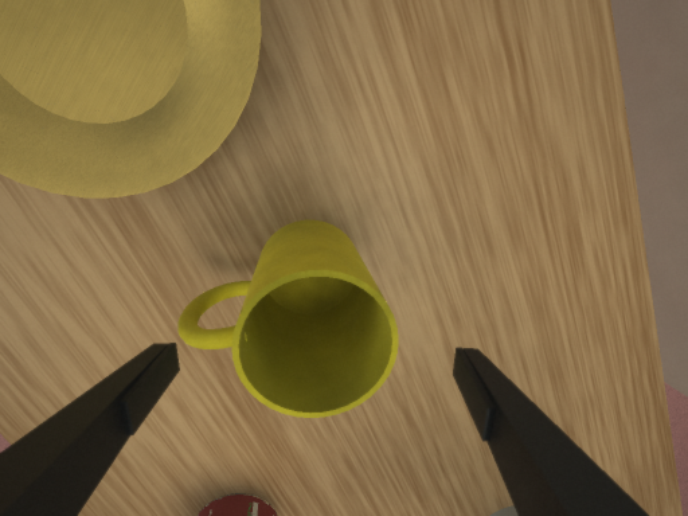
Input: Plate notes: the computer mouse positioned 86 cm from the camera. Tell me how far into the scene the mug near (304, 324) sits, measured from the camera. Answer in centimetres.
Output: about 26.3 cm
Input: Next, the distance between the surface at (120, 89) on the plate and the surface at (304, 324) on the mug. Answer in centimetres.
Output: about 18.9 cm
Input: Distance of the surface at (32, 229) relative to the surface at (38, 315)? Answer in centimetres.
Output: about 6.3 cm
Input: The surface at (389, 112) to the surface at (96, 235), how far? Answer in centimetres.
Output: about 21.6 cm
